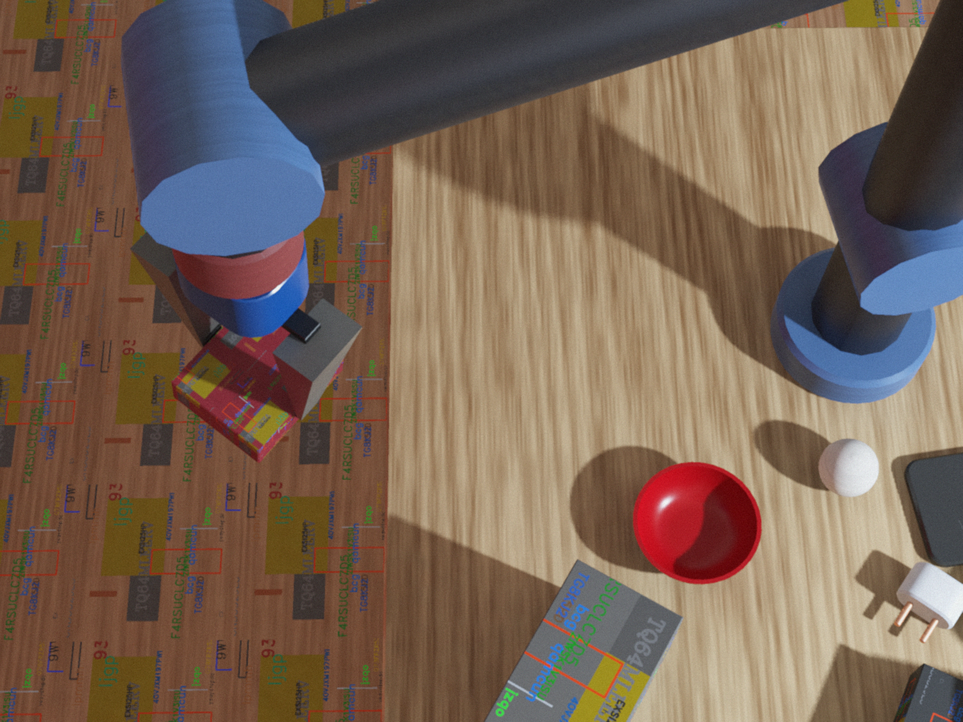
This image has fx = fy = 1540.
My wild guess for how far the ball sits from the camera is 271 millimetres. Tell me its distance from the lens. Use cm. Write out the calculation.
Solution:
True size ≈ 3.8 cm
Edges: (823, 452), (873, 482)
Size in pixels = √((873 - 823)² + (482 - 452)²) = 58 px
Depth = focal length × true size / size in pixels = 1540 × 3.8 / 58 = 100.9 cm
